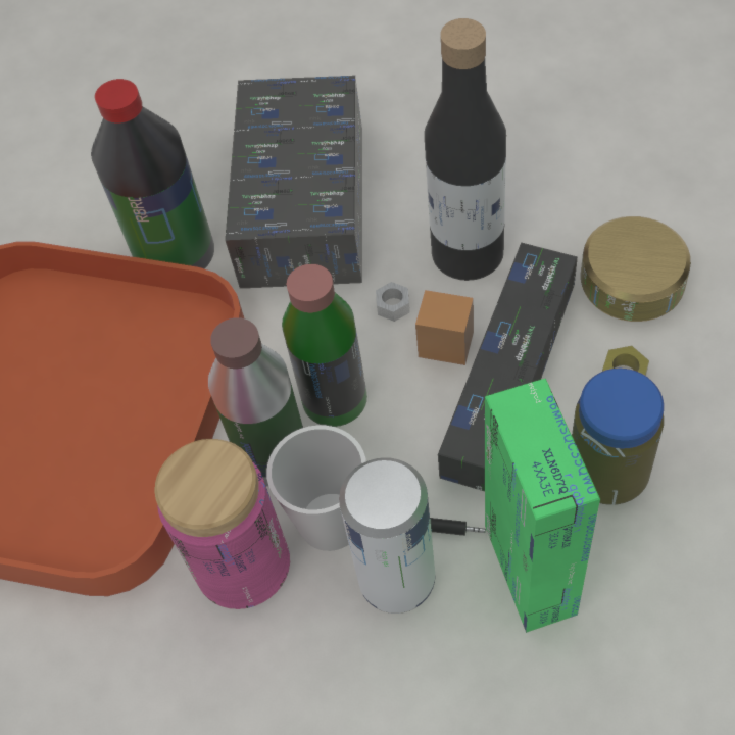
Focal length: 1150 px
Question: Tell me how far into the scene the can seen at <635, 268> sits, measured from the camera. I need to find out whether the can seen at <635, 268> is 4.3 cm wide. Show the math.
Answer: Actual span: about 8.2 cm
Edges: (582, 260), (687, 277)
Span in pixels = sqrt((687 - 582)^2 + (277 - 260)^2) = 106 px
Distance = focal length * actual span / span in pixels = 1150 * 8.2 / 106 = 89.0 cm
